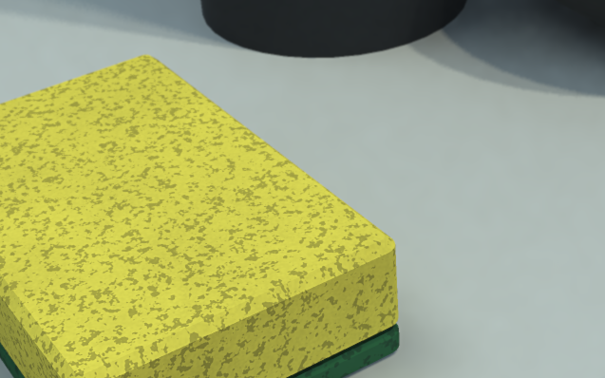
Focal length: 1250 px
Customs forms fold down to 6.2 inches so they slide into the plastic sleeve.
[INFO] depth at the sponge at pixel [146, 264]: 9.7 inches
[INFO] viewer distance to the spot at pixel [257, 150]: 11 inches
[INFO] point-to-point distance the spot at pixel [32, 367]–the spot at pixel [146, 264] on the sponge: 1.2 inches
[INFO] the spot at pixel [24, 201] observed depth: 10.6 inches
